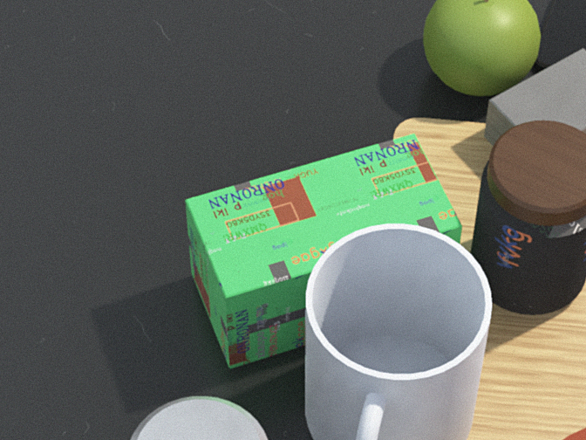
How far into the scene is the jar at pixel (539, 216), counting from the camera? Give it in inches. Maybe 35.1 in.
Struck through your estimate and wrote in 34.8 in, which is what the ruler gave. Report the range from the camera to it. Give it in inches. The camera is 34.8 in from the jar at pixel (539, 216).
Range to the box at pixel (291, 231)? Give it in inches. That's 35.7 in.
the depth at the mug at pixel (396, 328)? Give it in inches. It's 37.1 in away.
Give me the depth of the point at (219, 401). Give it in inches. The camera is 31.2 in from the point at (219, 401).
